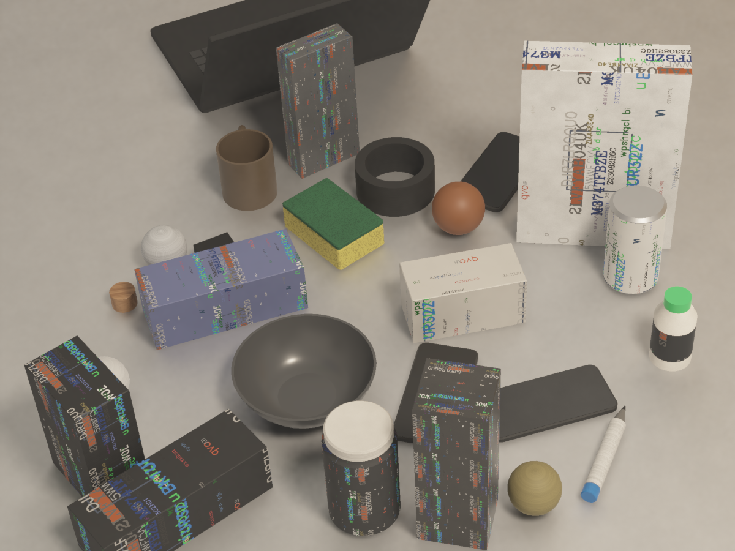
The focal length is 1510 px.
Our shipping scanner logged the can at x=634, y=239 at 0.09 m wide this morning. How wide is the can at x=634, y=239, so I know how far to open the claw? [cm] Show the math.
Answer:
True size = 9.0 cm, as given
Answer: 9.0 cm
